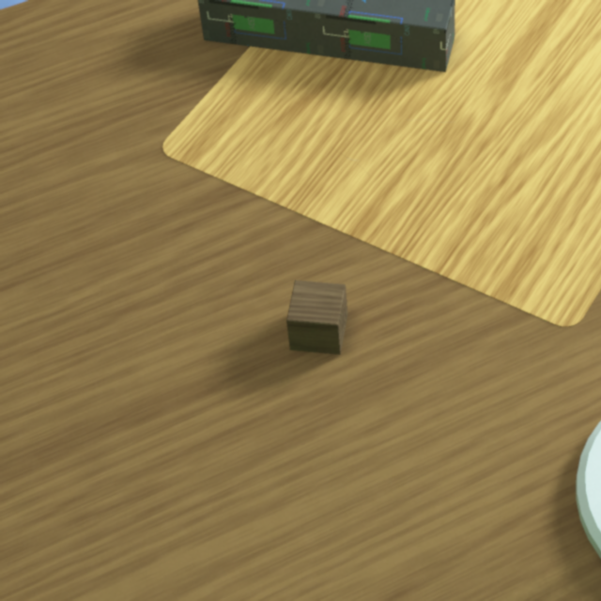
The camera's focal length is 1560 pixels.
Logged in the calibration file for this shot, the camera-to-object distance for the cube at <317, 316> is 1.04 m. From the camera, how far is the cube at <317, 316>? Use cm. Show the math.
Depth = 104.0 cm (as stated)
No estimate is needed, so the answer is 104.0 cm.
